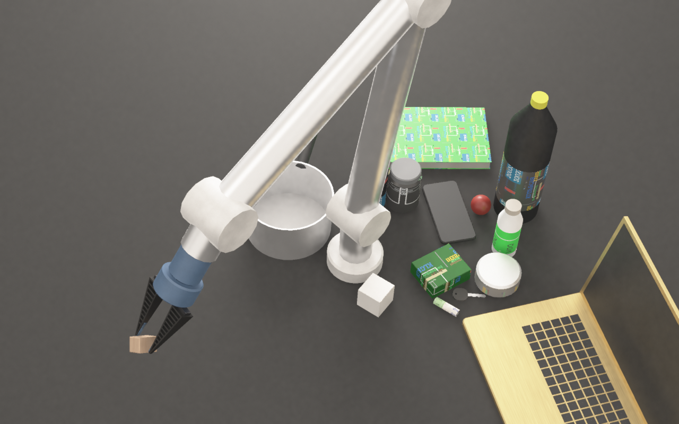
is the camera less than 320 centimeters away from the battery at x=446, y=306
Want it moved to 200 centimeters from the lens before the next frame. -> yes
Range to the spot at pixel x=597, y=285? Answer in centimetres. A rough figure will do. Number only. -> 241
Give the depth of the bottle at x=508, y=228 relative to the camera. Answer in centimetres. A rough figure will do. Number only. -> 246
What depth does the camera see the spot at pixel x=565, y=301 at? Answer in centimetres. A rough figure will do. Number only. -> 246
